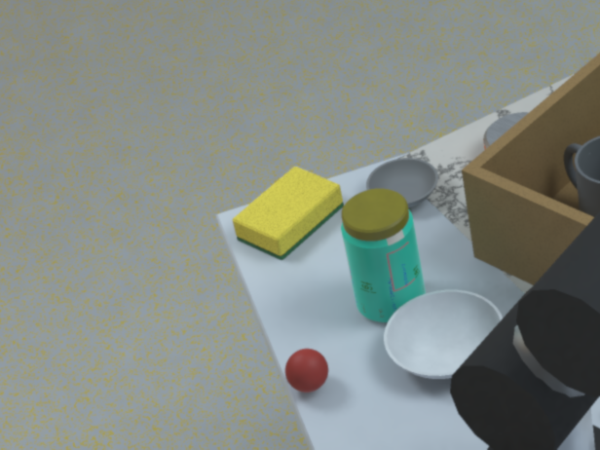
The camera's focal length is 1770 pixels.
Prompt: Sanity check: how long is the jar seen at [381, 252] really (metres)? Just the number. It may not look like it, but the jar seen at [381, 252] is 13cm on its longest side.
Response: 0.13

